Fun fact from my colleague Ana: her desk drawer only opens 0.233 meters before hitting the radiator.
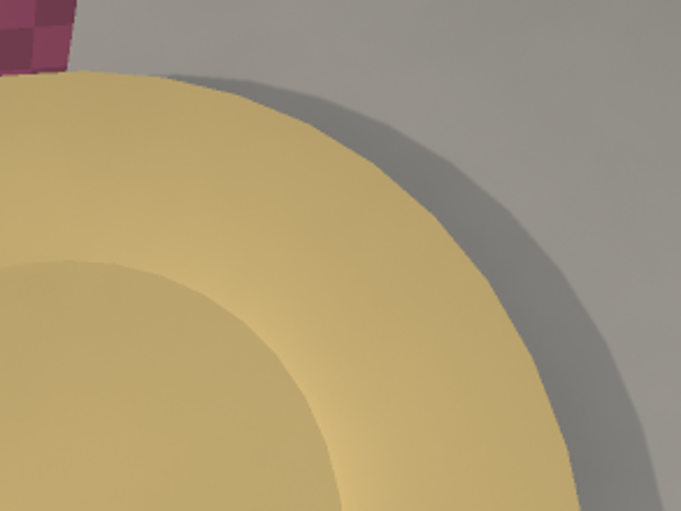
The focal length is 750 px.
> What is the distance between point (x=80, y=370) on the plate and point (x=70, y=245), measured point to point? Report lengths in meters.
0.036
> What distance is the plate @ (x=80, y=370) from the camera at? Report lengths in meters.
0.205
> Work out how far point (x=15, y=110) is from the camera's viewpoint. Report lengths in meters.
0.222
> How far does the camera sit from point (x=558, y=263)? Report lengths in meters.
0.221
